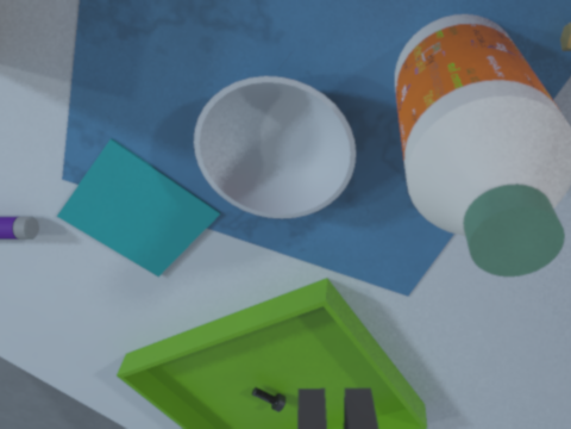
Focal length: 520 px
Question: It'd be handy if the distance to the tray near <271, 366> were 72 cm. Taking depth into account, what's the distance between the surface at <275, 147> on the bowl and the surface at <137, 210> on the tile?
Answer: Approximately 11.2 cm

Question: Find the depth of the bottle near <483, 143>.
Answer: Approximately 17.7 cm

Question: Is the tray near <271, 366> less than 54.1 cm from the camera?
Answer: Yep

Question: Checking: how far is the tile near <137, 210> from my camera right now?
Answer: Approximately 35.8 cm

